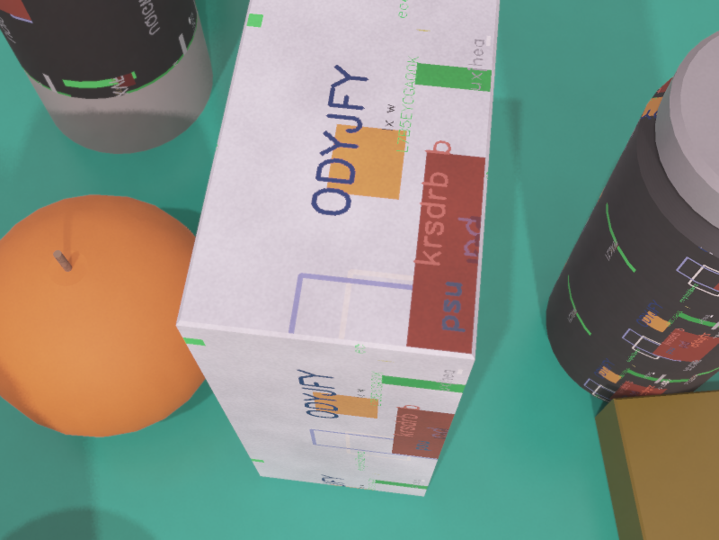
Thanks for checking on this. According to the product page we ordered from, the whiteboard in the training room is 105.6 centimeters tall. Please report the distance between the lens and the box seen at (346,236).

17.8 centimeters

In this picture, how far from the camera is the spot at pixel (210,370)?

19.6 centimeters

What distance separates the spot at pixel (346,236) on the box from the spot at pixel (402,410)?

5.3 centimeters

